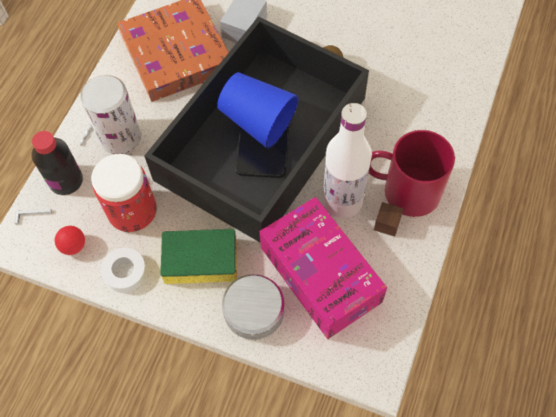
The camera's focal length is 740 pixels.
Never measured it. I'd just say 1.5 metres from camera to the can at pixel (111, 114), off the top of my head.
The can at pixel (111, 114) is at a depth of 1.05 metres.
